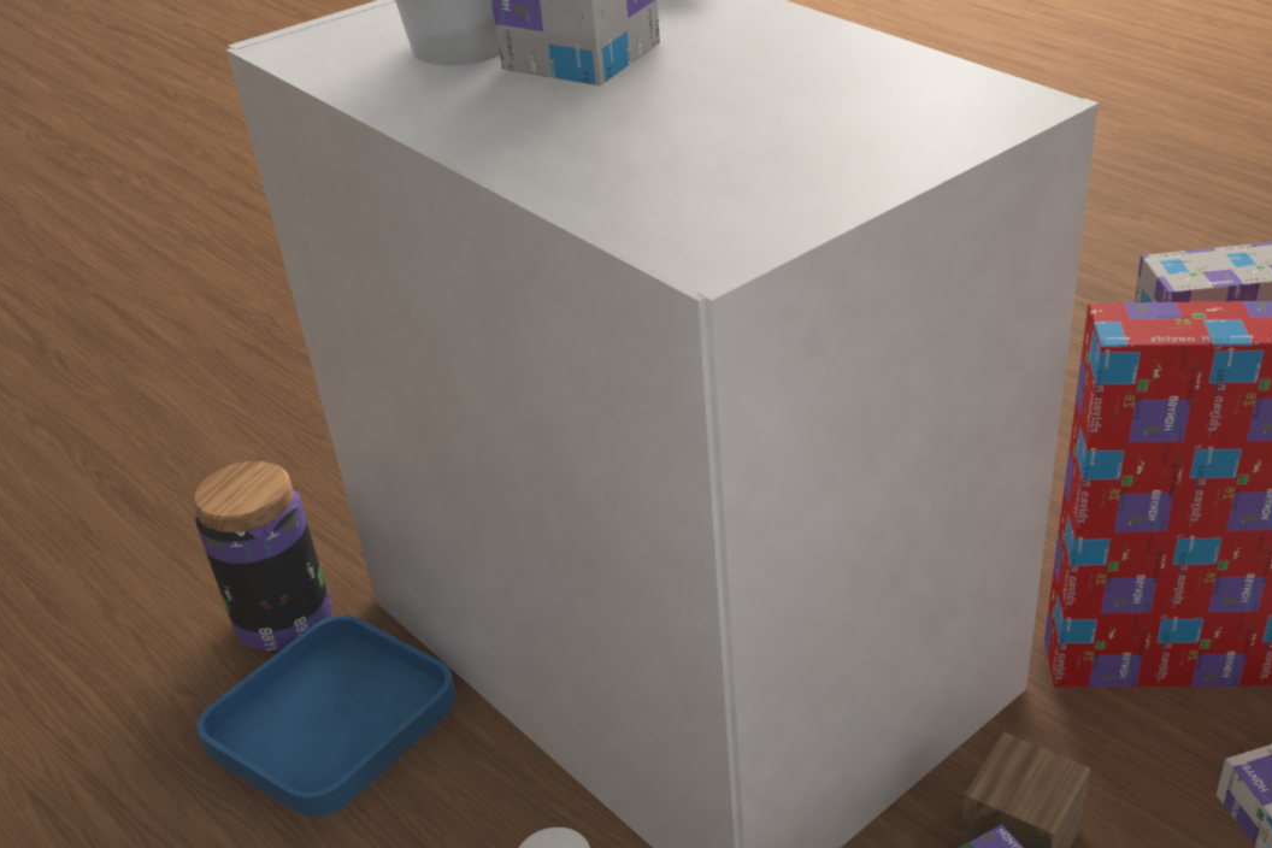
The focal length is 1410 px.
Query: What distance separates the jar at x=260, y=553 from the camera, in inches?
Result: 39.9 in
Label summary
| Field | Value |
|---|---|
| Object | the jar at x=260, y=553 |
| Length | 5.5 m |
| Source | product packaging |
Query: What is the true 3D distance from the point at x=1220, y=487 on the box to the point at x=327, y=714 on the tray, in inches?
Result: 25.3 in
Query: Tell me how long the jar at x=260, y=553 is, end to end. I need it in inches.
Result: Roughly 5.5 in. The 5.5 m figure must have the wrong number or unit.
